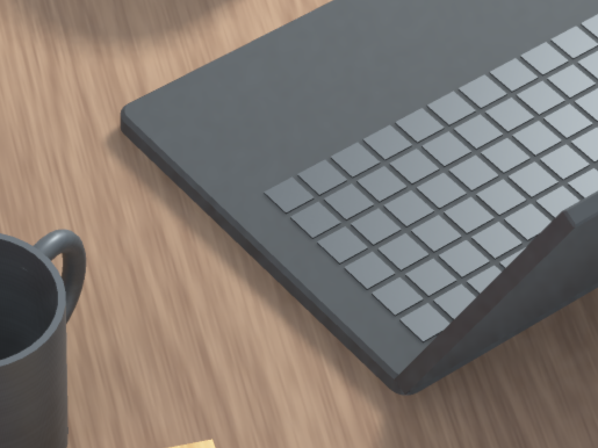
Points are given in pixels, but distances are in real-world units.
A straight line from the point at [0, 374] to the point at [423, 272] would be 0.7ft long.
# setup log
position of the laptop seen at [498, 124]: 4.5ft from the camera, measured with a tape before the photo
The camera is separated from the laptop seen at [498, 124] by 4.5ft.
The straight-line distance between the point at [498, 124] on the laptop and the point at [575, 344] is 0.4ft.
